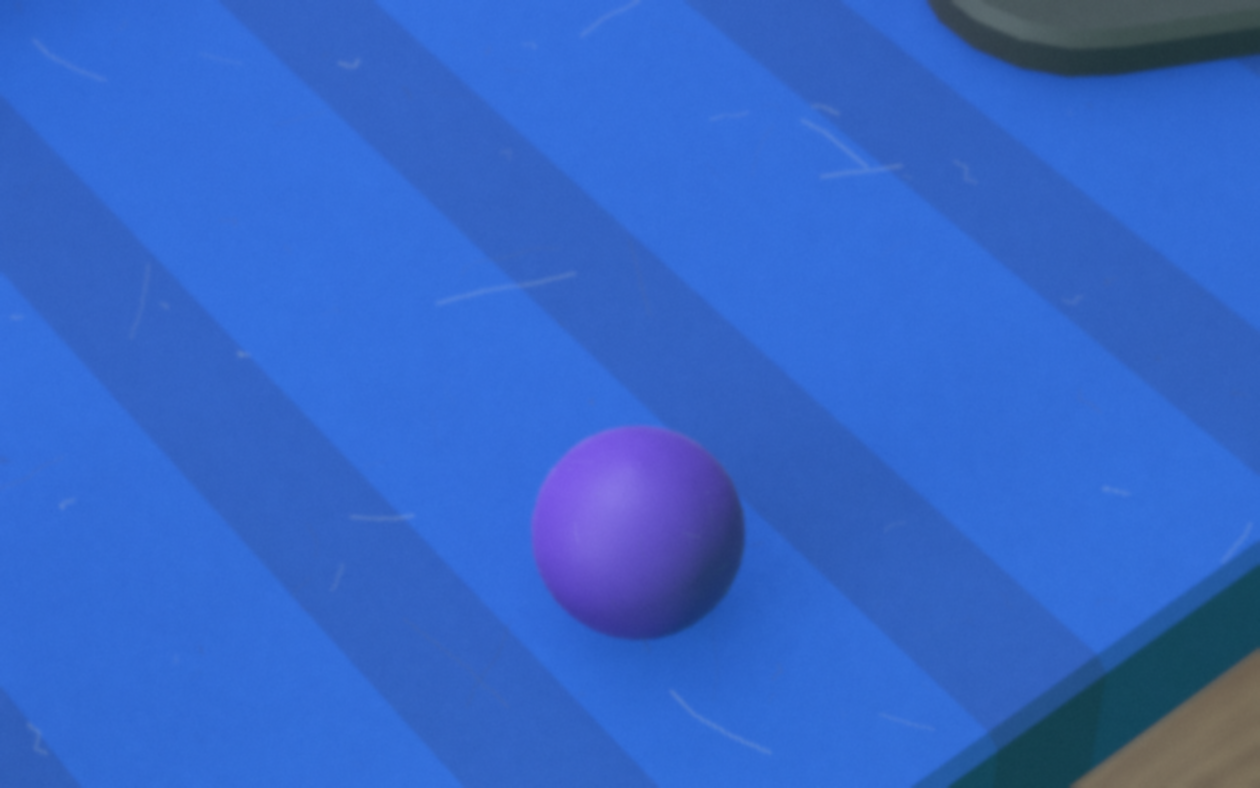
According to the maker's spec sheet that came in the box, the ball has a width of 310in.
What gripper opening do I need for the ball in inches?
I think there's been a mix-up: it looks like 1.1in, not 310in.
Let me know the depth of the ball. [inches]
14.8in
